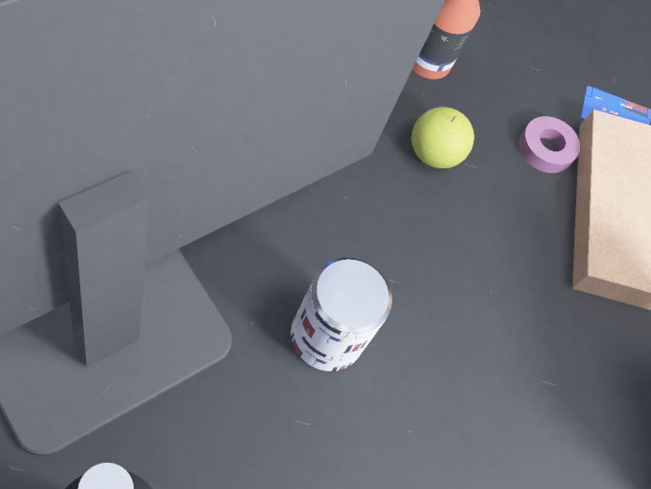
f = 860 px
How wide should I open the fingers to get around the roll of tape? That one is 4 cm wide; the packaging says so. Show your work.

True size ≈ 4.0 cm (from the question)
No estimate is needed, so the answer is 4.0 cm.
